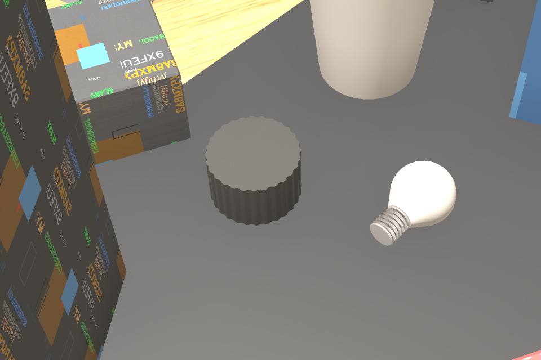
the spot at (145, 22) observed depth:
0.42m
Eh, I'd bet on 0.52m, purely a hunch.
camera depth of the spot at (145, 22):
0.42m
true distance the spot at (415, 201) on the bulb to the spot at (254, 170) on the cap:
0.07m
